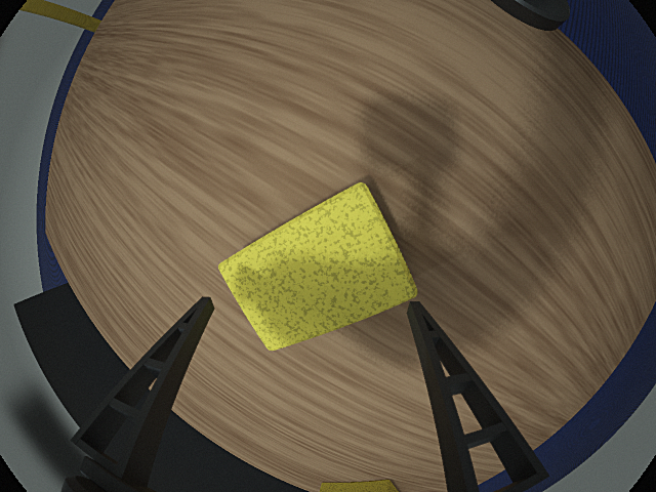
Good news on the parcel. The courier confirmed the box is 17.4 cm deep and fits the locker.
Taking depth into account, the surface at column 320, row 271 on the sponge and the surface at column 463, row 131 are 11.4 cm apart.
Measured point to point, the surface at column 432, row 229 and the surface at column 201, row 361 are 22.7 cm apart.
